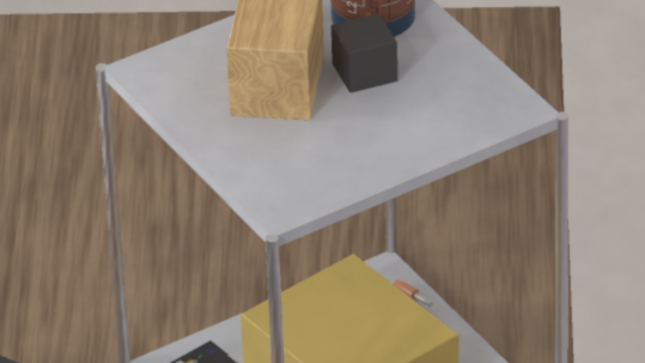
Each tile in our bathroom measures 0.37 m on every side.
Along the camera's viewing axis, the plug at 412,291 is 3.66 m out.
